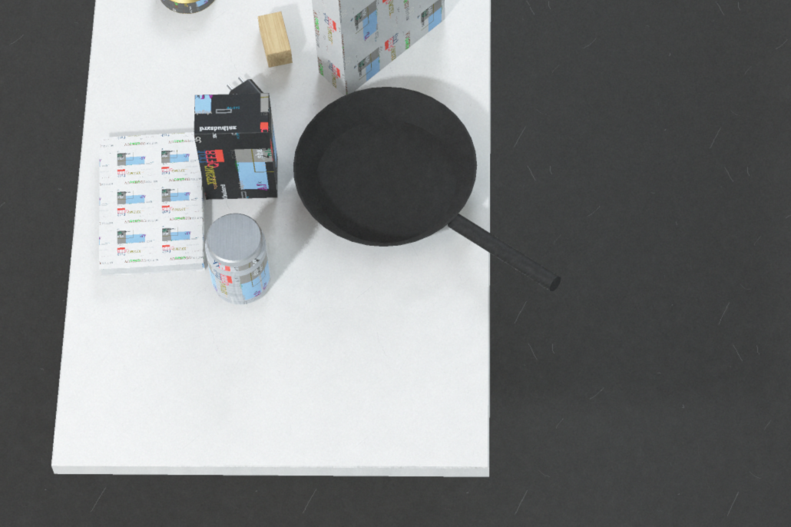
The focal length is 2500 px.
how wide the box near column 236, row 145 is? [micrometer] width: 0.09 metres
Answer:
0.09 metres
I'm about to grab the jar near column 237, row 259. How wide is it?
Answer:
0.07 metres
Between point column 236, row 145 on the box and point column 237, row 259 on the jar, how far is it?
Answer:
0.14 metres
